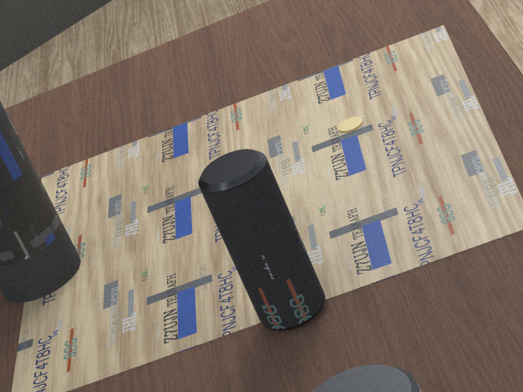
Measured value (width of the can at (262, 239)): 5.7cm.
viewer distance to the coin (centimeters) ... 154.3
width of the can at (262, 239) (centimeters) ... 5.7
